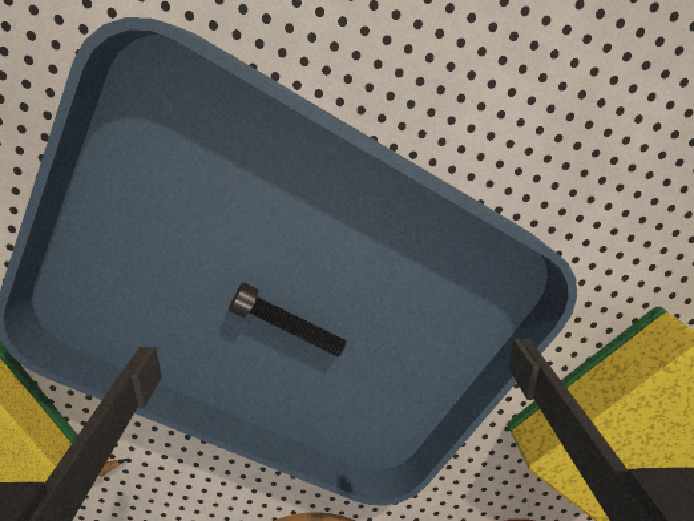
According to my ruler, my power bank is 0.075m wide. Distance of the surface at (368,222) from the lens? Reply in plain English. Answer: That's 0.217m.
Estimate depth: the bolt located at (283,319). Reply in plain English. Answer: I'd estimate 0.222m.
